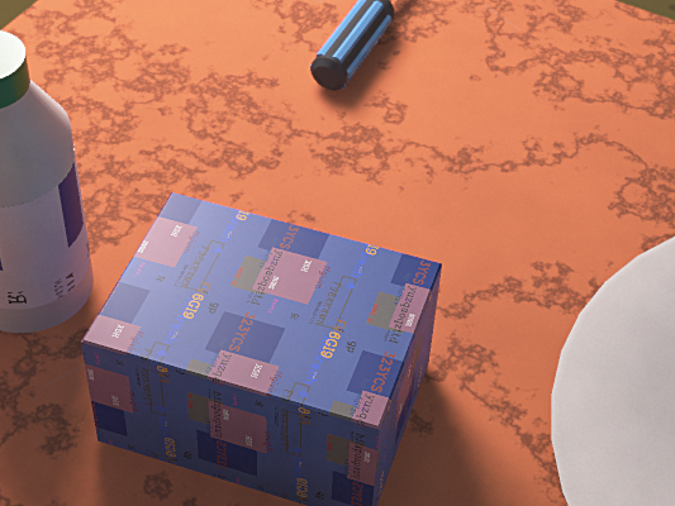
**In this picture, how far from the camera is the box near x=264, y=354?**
18 inches.

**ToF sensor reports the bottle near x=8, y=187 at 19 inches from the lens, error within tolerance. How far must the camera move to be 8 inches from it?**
11 inches.

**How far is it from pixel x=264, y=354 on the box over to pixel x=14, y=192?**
4.4 inches.

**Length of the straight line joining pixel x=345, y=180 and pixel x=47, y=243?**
6.1 inches.

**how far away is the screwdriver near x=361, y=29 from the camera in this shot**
25.8 inches.

